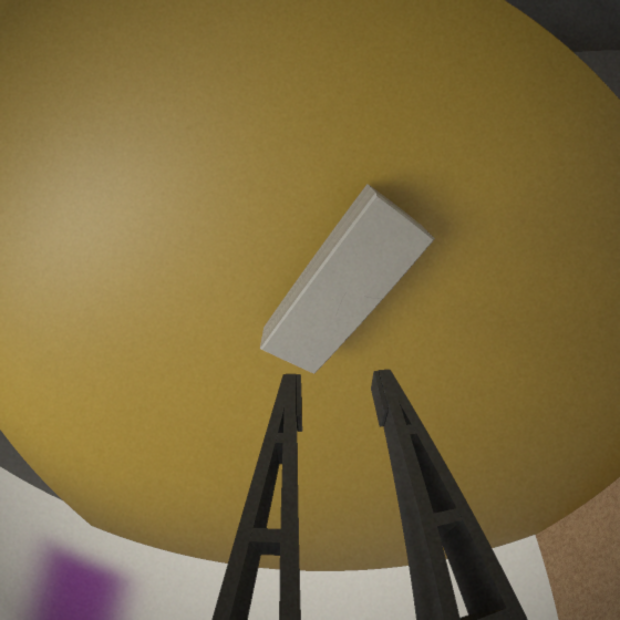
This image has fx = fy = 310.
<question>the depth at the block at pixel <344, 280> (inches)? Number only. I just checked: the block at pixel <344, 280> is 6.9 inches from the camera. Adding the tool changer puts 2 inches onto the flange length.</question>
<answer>6.9</answer>
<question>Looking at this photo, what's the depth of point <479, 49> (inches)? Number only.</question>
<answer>4.6</answer>
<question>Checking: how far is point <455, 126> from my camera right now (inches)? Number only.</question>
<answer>5.8</answer>
